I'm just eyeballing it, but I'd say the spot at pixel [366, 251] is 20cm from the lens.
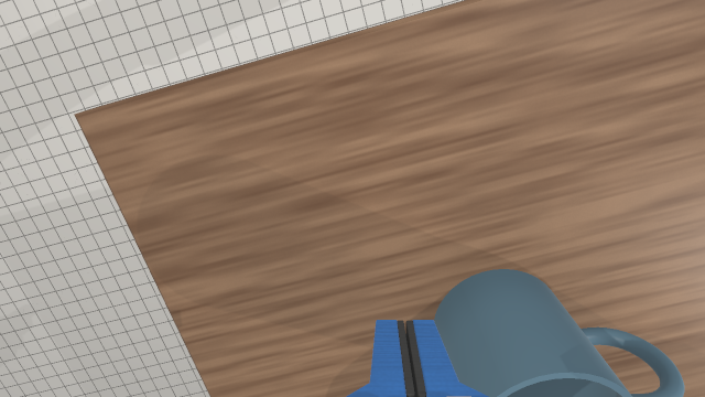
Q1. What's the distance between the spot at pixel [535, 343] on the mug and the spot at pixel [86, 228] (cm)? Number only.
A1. 121.9

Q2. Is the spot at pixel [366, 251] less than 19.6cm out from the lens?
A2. No.

